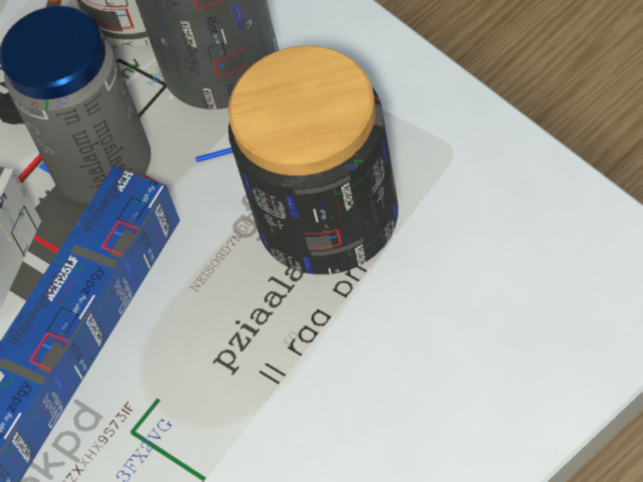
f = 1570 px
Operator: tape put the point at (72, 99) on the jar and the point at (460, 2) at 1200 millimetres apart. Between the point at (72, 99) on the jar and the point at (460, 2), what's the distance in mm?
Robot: 1200 millimetres, going by the figure you gave.
